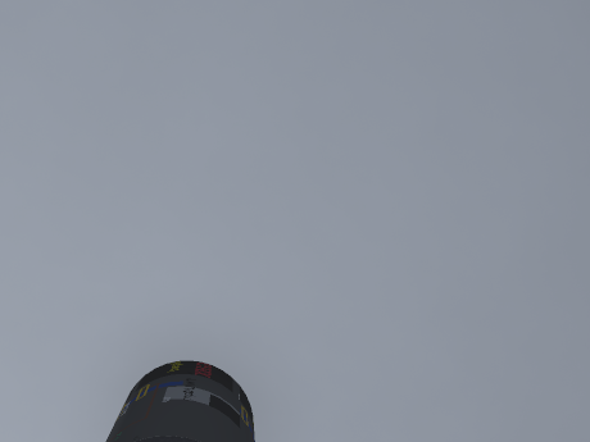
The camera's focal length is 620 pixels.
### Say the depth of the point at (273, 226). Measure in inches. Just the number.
13.4

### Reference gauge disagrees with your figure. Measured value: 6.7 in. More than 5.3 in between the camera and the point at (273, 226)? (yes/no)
yes

